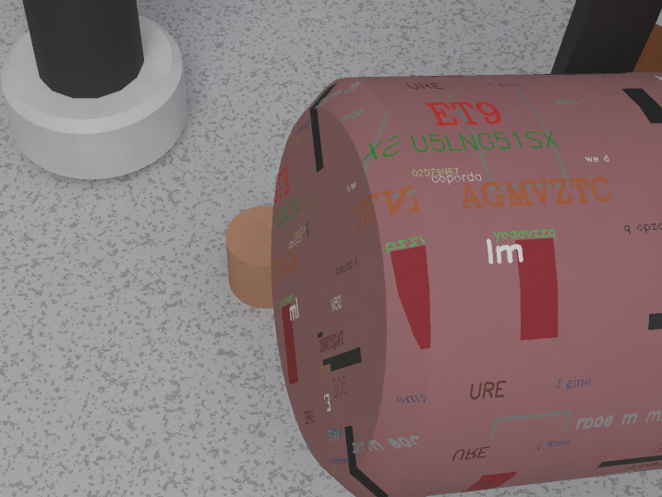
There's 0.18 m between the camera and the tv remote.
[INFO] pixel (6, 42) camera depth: 0.574 m.
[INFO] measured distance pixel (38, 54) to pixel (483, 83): 0.284 m.
